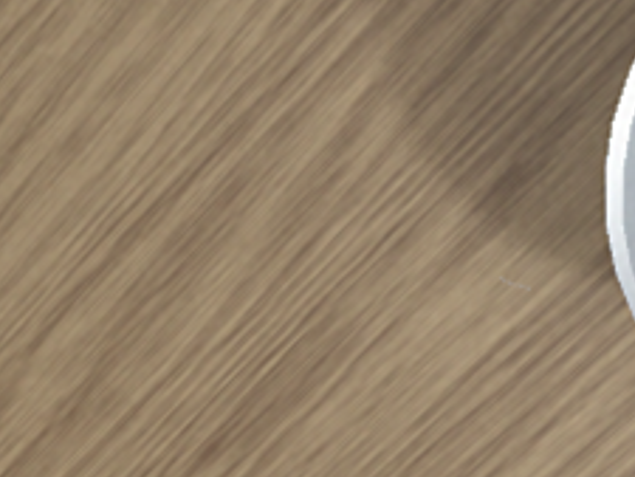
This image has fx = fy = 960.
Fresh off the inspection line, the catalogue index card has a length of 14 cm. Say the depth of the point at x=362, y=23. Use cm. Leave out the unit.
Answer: 22.1
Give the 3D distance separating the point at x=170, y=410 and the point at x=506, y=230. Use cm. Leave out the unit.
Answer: 9.7
